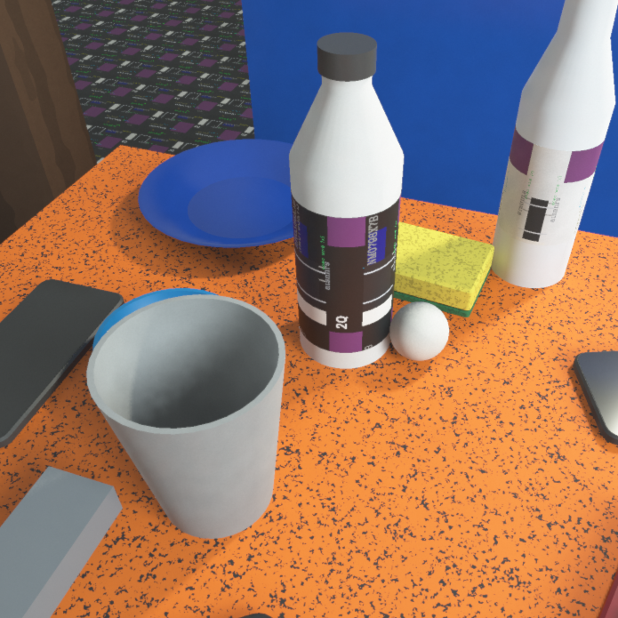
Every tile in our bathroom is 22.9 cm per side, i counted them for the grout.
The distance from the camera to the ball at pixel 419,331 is 42.6 cm.
